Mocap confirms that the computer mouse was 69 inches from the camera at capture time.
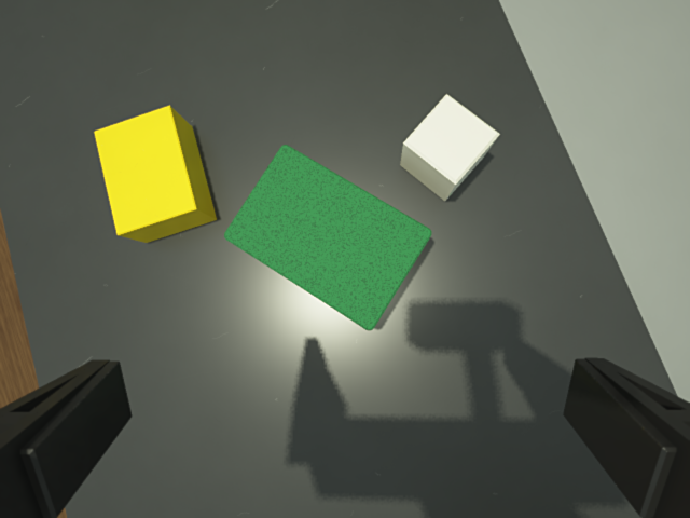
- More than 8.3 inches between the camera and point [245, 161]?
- Yes.
